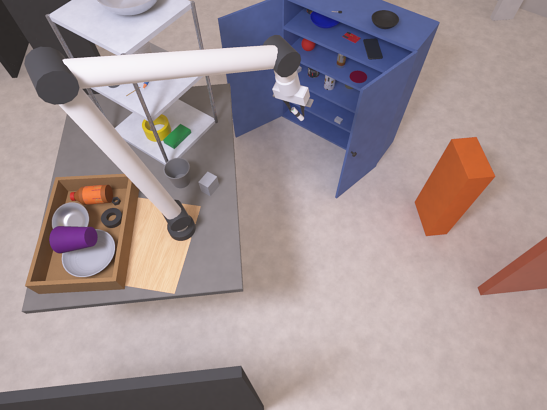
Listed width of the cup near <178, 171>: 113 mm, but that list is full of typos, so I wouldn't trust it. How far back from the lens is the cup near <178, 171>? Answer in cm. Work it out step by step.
True size ~ 8.7 cm
Endpoints: (164, 173), (189, 172)
Apparent size = sqrt((189 - 164)**2 + (173 - 172)**2) = 25 px
Focal length ~ 390 px
Distance = focal length * true size / apparent size = 390 * 8.7 / 25 = 135.7 cm
